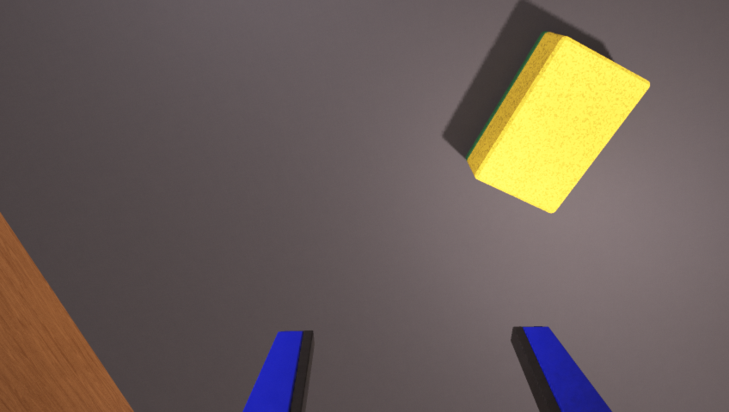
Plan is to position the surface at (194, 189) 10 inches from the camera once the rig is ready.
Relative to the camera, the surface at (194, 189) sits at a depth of 14 inches.
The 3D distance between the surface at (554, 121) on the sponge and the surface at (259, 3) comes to 9 inches.
